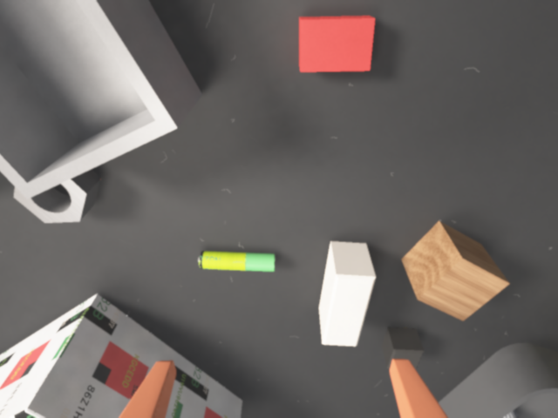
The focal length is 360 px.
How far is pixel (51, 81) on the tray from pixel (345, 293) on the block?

~174 millimetres

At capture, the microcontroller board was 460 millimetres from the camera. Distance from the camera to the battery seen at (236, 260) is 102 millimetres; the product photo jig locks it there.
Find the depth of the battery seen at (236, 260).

102 millimetres

